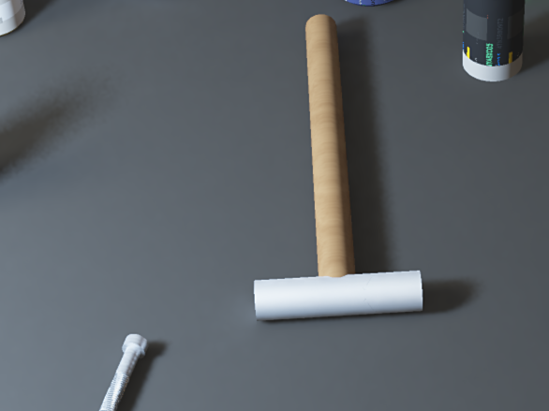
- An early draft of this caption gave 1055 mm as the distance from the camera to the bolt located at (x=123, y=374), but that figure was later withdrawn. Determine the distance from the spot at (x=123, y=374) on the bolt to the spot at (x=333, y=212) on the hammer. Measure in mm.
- 187 mm
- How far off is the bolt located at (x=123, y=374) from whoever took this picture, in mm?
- 1069 mm
